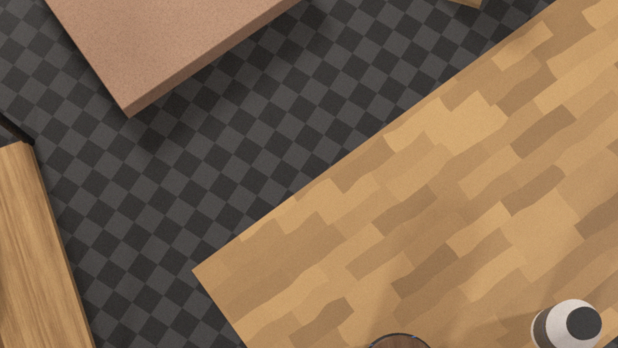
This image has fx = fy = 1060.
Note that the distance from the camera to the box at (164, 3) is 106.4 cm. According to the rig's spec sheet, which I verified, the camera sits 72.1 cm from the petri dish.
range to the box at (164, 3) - 106.4 cm
